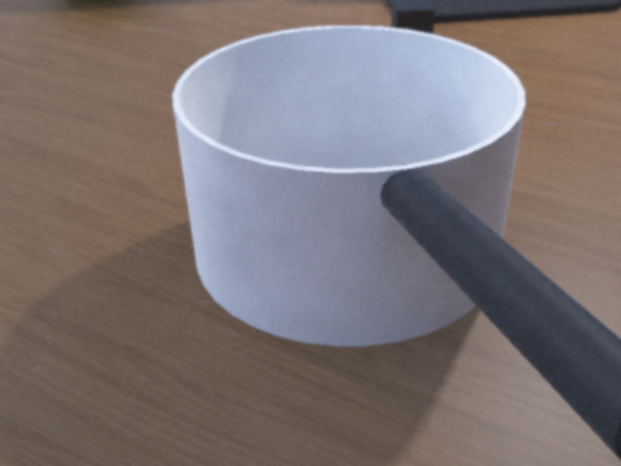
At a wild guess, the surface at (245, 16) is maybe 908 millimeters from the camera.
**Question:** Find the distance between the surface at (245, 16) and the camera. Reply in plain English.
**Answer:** I'd estimate 772 millimeters.

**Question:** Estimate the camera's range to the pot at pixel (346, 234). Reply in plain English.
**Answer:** 354 millimeters or so.

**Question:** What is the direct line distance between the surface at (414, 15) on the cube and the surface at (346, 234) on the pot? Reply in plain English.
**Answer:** They're about 386 millimeters apart.

